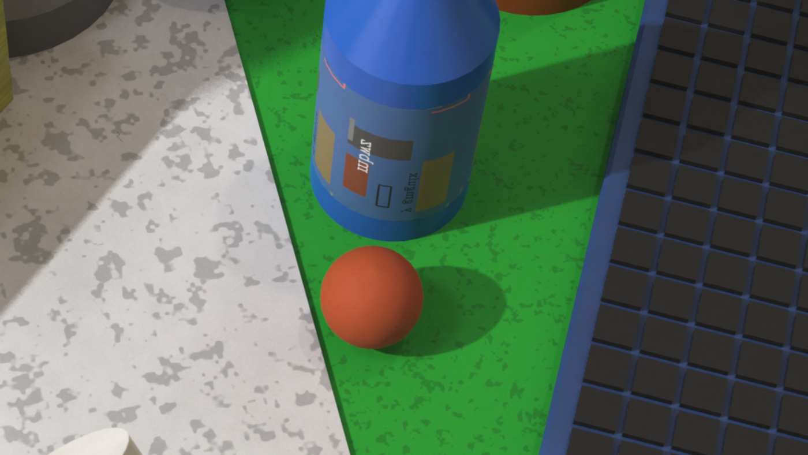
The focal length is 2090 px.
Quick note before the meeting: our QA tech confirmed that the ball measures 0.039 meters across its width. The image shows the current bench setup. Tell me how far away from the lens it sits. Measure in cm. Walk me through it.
Actual size: about 3.9 cm (given)
Edge pixels: (330, 266), (412, 327)
Size in the image = sqrt((412 - 330)^2 + (327 - 266)^2) = 102 px
Distance = focal length * actual size / size in the image = 2090 * 3.9 / 102 = 79.9 cm
